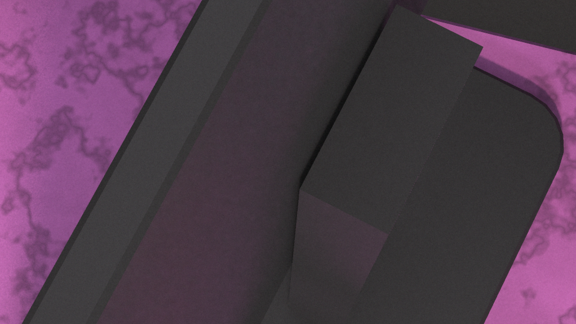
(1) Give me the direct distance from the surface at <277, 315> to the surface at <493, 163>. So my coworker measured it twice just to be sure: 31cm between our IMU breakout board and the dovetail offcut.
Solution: 11.8cm
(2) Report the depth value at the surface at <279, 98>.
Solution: 23.8cm
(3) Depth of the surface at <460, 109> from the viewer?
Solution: 63.9cm
